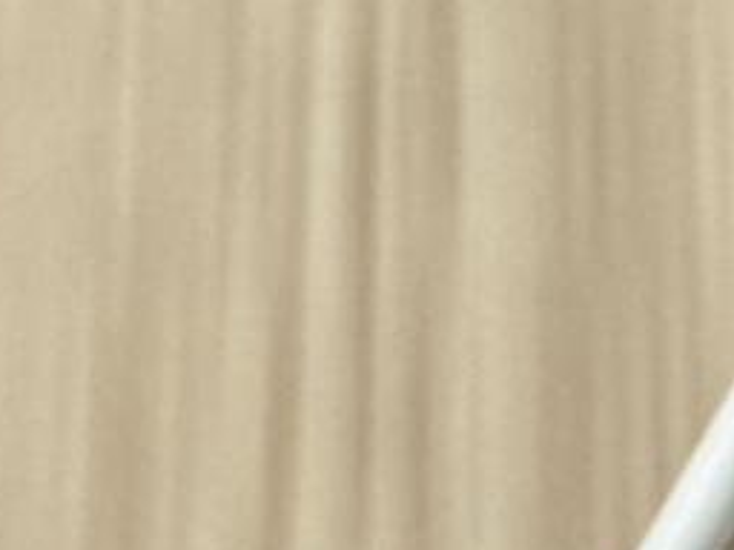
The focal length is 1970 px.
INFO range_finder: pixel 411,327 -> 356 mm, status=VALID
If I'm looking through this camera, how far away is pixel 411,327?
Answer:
356 mm.
